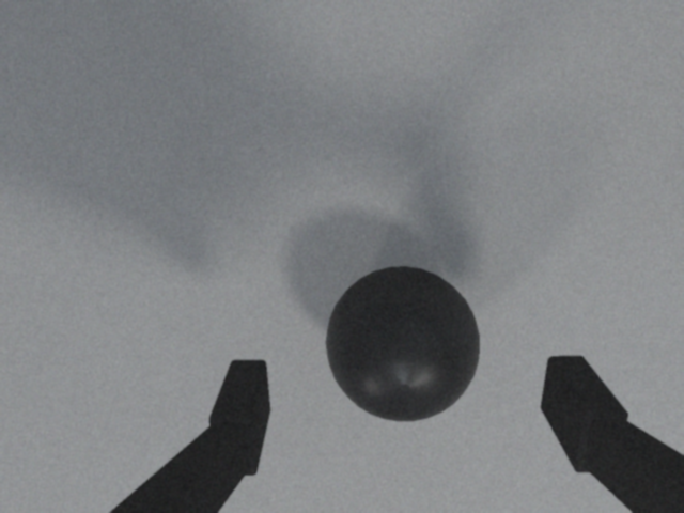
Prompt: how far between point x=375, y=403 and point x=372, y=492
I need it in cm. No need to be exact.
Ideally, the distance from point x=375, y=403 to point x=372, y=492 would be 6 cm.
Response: Somewhere around 8 cm.

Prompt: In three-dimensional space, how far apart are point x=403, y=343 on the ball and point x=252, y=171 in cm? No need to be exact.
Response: Looks like 6 cm.

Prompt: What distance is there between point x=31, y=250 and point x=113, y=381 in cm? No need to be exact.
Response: About 5 cm.

